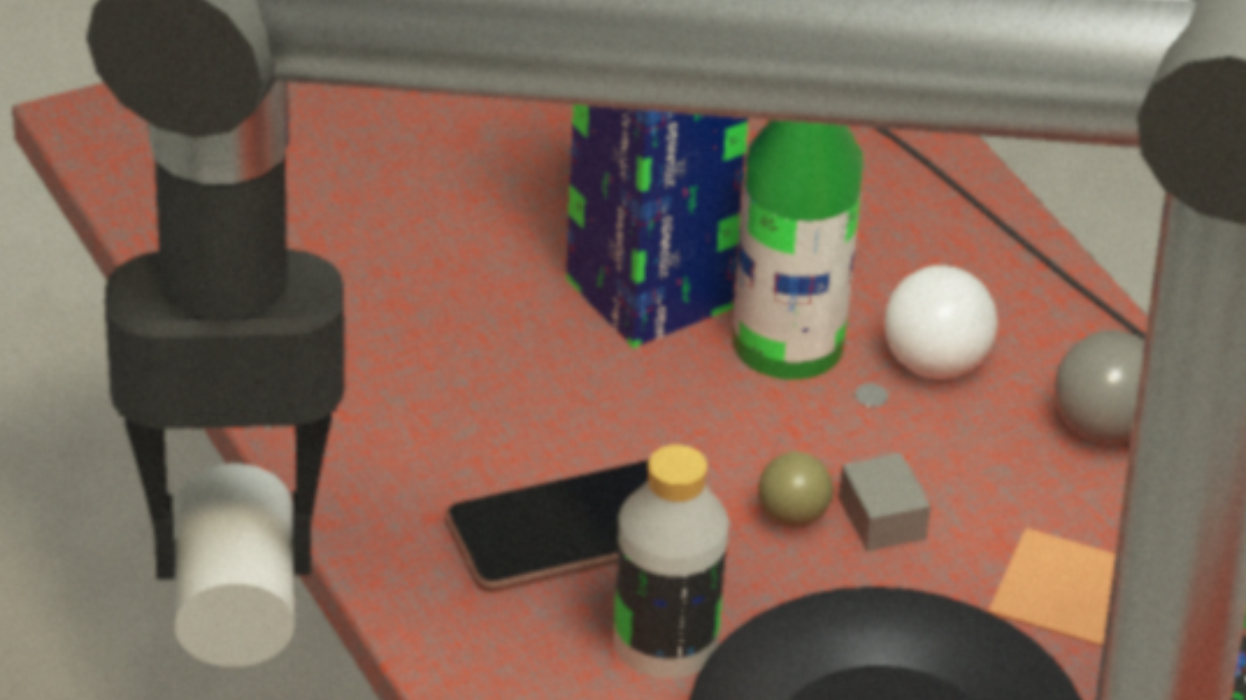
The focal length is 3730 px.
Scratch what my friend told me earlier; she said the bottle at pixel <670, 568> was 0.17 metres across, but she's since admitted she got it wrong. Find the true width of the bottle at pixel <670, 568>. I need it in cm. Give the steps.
Depth: about 197.7 cm
Endpoints: (619, 559), (724, 565)
Span in the image = sqrt((724 - 619)^2 + (565 - 559)^2) = 105 px
True span = depth * span in the image / focal length = 197.7 * 105 / 3730 = 5.6 cm
